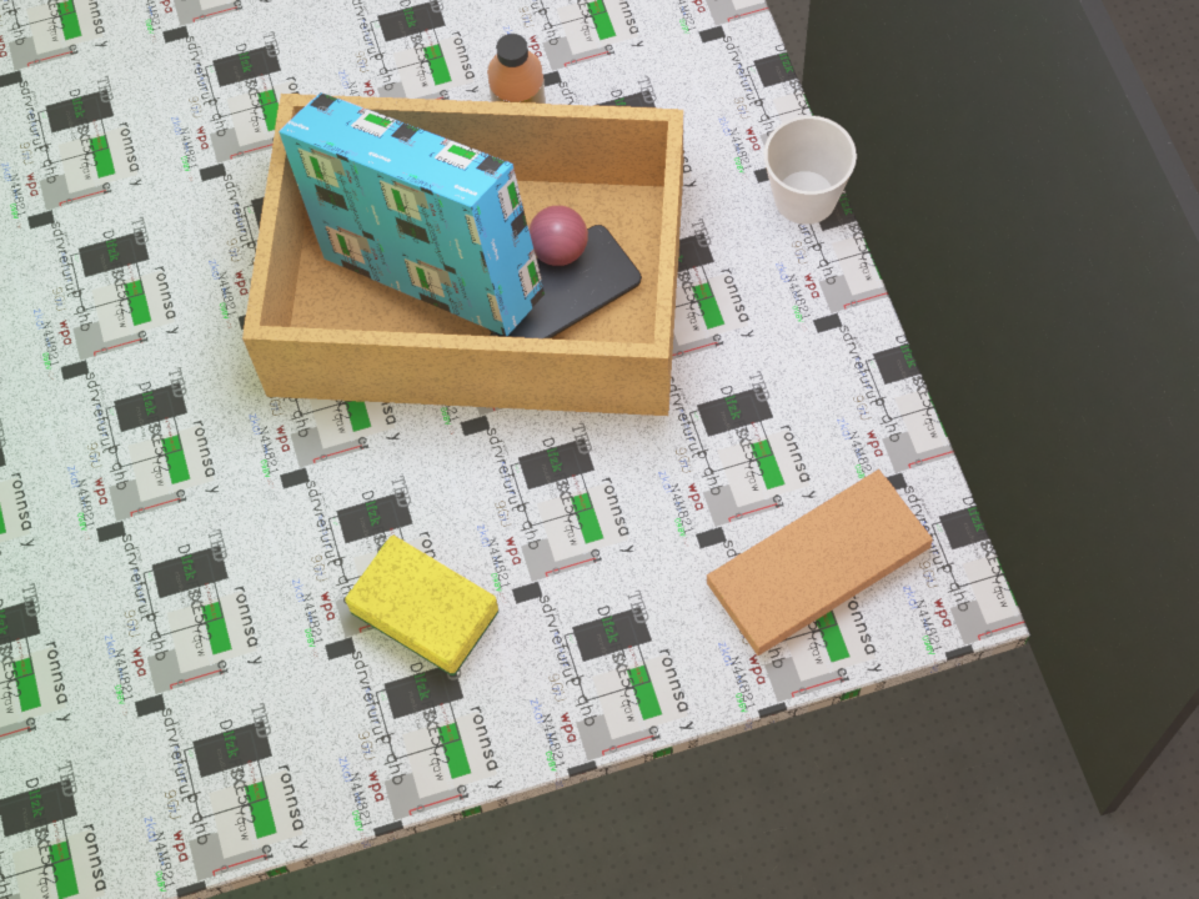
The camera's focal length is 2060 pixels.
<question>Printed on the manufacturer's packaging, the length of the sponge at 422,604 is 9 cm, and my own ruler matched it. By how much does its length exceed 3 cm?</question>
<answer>It works out to 6 cm.</answer>
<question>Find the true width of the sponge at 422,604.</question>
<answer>6 cm wide.</answer>
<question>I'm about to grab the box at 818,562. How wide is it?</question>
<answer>6 cm wide.</answer>
